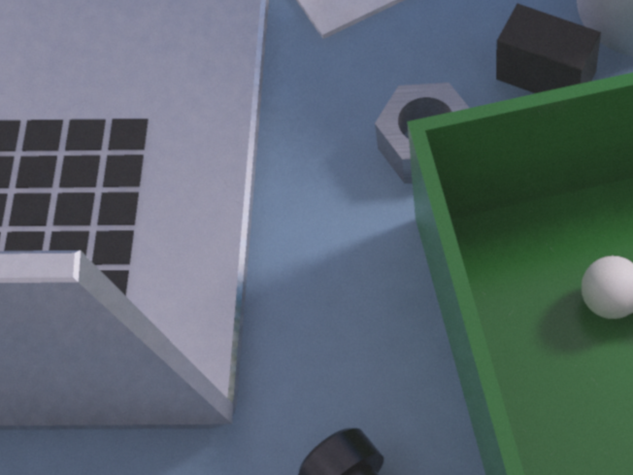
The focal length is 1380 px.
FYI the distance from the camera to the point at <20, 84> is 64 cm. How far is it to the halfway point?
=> 32 cm
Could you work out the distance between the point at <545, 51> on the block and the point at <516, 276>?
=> 10.1 cm
